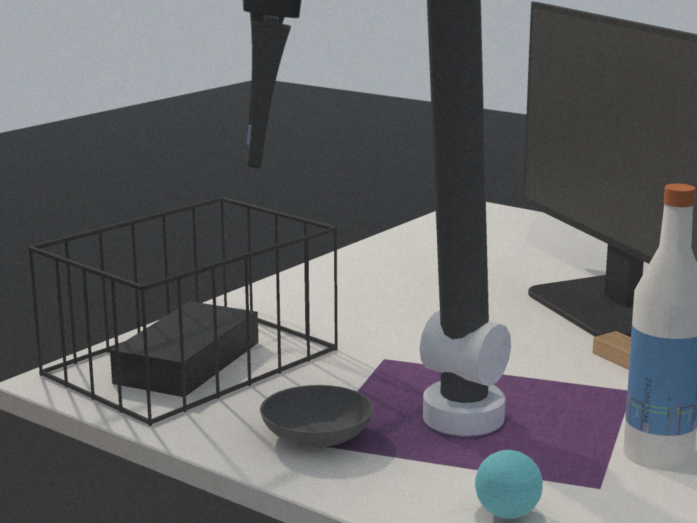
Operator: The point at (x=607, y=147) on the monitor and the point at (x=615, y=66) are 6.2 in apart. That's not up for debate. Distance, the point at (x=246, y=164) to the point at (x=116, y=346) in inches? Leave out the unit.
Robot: 224
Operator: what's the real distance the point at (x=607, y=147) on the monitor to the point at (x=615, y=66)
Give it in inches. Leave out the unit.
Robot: 6.2
